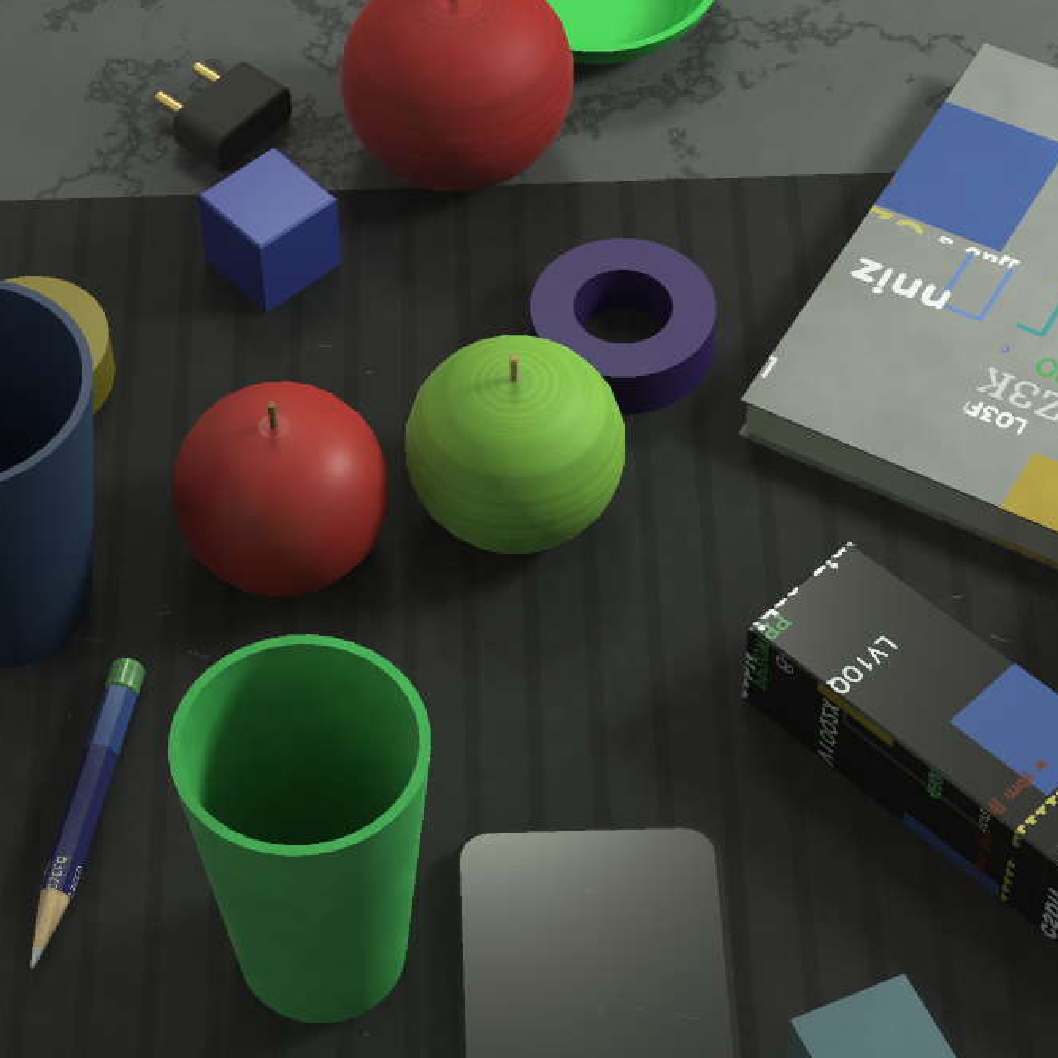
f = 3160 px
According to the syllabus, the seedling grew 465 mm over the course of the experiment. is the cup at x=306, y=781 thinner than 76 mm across yes
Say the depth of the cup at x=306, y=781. around 885 mm
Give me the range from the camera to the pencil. around 933 mm
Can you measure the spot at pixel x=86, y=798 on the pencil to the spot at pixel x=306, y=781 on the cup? around 81 mm
